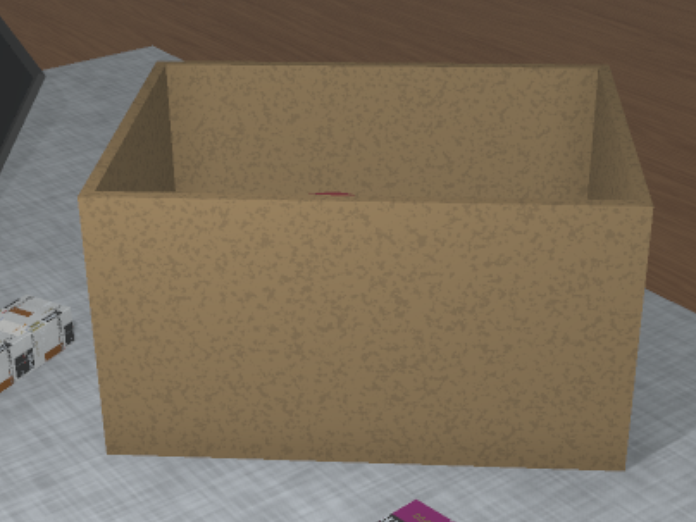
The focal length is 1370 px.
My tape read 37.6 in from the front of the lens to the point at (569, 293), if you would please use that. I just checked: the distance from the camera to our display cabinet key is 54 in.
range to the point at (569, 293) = 37.6 in
